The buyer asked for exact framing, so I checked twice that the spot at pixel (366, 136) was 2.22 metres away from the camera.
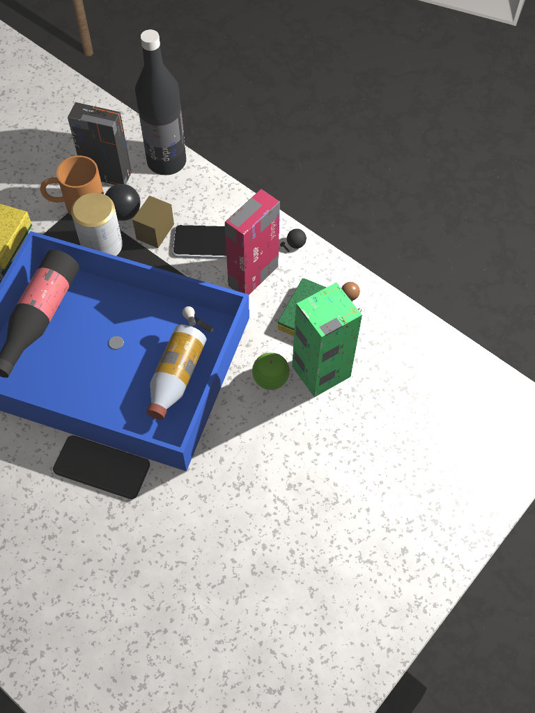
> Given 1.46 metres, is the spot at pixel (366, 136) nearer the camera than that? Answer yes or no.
no
